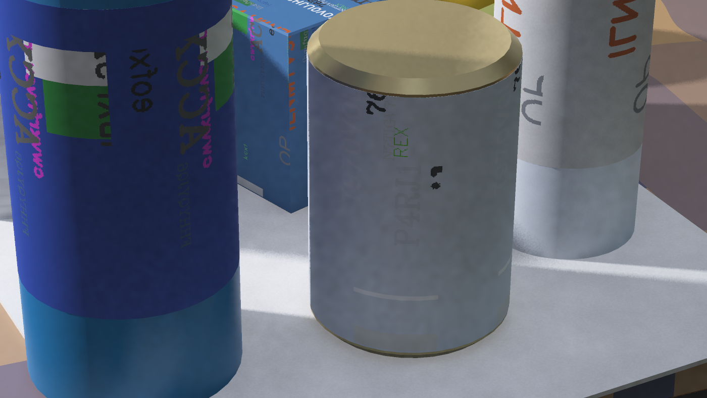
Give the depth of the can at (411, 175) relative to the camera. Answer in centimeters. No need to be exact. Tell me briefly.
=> Depth: 62 cm.
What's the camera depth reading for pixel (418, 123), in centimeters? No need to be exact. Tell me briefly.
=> Estimated at 61 cm.
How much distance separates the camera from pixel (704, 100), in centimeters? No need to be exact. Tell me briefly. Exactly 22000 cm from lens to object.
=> Roughly 84 cm. The 22000 cm figure must have the wrong number or unit.
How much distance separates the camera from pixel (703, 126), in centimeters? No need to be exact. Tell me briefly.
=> I'd estimate 82 cm.
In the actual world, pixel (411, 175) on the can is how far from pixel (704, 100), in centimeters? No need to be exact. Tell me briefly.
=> approx 27 cm
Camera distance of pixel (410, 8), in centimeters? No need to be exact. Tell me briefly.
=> About 65 cm from the camera.
